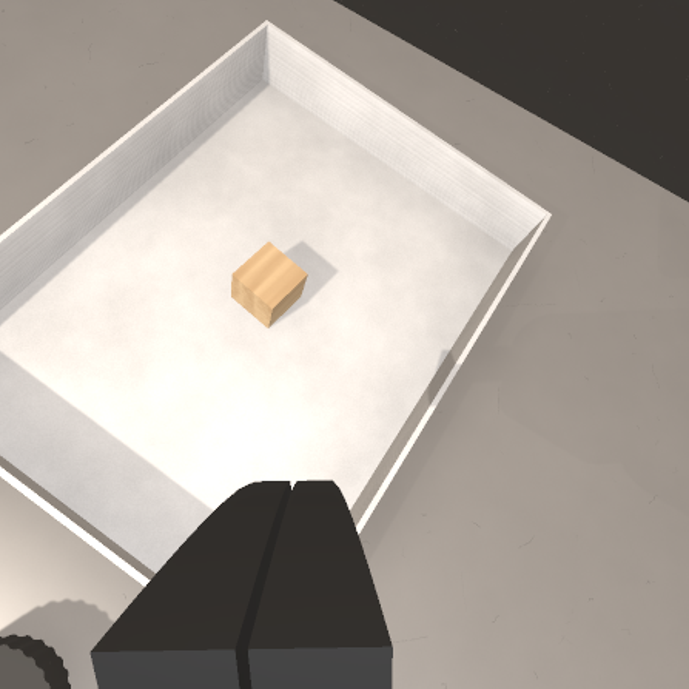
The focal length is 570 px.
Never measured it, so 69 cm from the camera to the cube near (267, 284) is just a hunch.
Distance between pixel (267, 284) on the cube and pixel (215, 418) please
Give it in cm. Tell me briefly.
roughly 7 cm
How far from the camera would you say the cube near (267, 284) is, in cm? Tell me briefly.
27.8 cm from the camera.
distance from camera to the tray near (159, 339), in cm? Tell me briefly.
It's 28.5 cm away.
